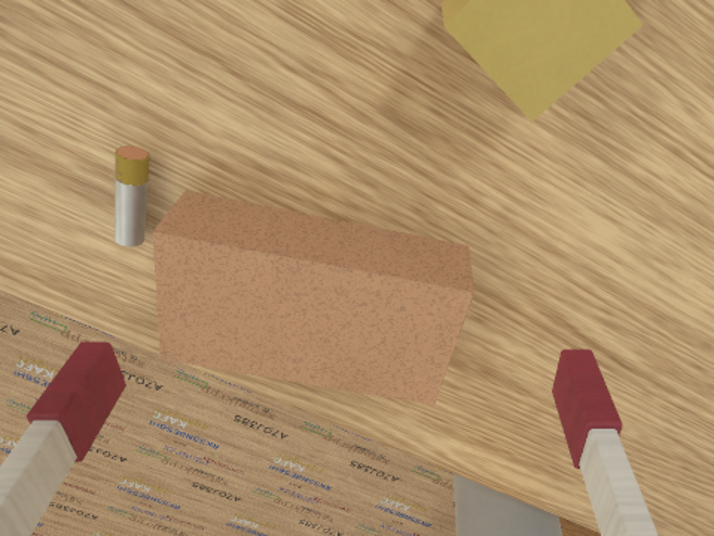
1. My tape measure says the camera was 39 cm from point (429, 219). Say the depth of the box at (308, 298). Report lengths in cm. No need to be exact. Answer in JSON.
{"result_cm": 37}
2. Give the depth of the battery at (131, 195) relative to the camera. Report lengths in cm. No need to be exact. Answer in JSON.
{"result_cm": 38}
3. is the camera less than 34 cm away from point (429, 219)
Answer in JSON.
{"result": false}
